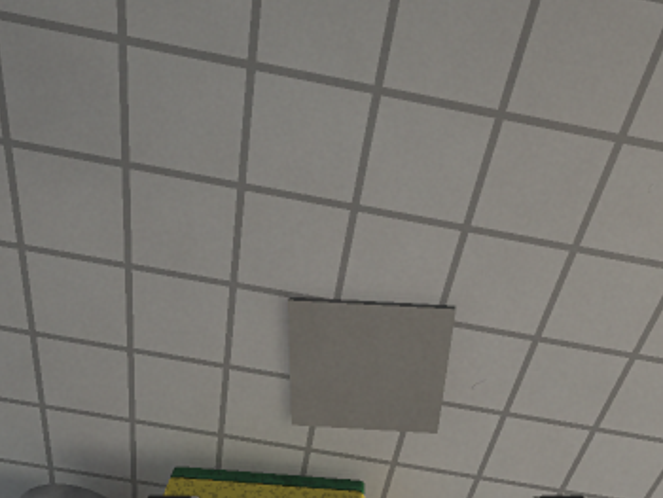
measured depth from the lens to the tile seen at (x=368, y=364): 9.5 in
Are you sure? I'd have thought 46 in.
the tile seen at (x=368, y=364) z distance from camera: 9.5 in
